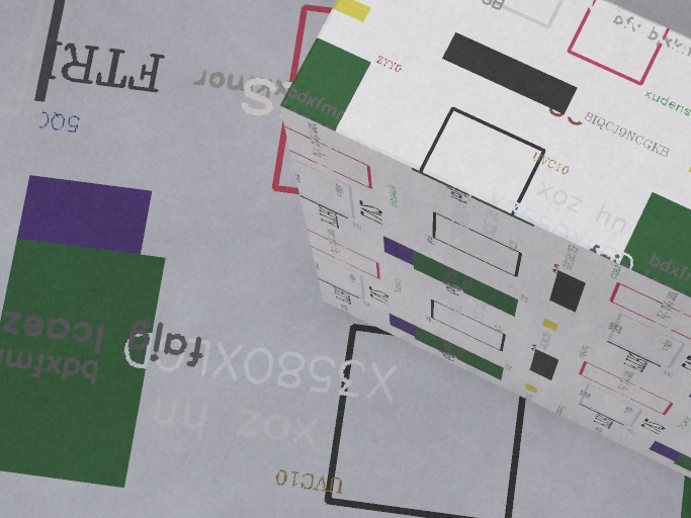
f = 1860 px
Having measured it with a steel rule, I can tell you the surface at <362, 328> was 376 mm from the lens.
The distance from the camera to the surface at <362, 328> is 376 mm.
